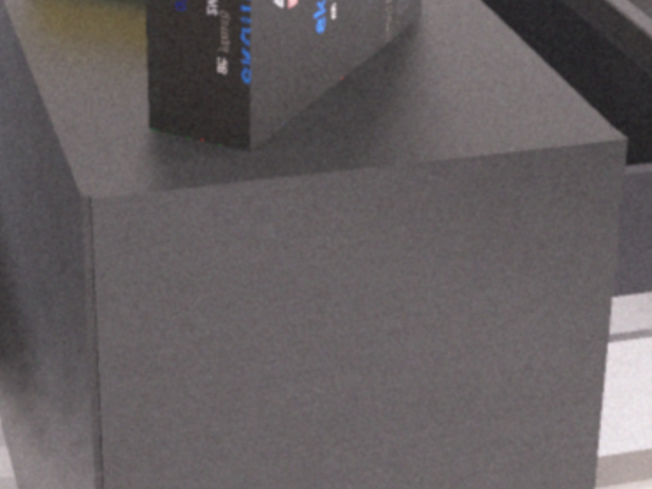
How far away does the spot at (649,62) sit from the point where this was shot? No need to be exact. ~40 in
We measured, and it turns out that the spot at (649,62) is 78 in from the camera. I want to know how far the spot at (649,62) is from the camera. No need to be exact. 78 in
